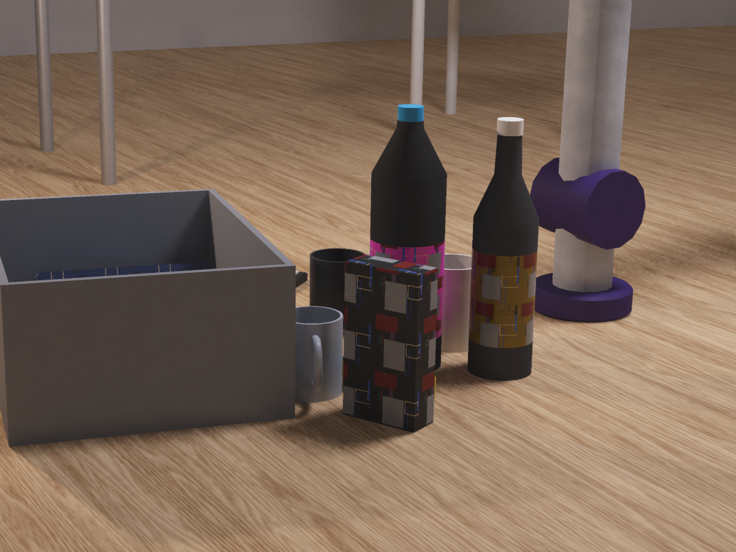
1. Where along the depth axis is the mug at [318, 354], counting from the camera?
1.54 metres
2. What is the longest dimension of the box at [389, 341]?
0.18 metres
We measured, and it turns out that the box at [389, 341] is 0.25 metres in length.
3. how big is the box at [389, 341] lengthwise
0.25 metres
